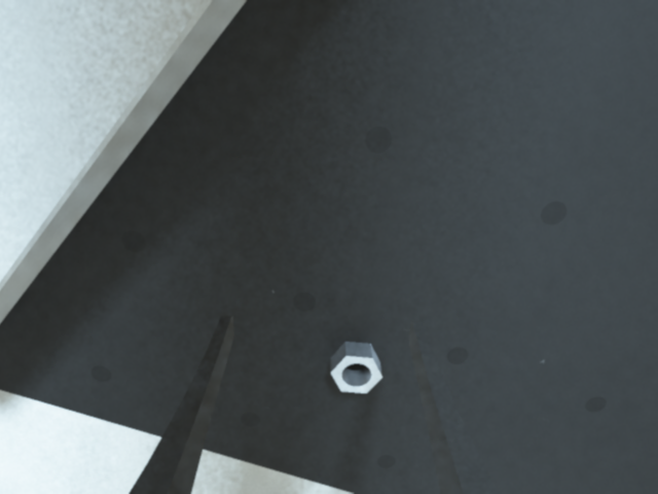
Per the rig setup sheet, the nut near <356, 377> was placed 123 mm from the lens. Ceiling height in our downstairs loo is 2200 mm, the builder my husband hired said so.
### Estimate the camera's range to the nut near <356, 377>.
123 mm

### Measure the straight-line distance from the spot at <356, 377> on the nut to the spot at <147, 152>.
78 mm

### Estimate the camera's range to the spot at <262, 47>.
90 mm

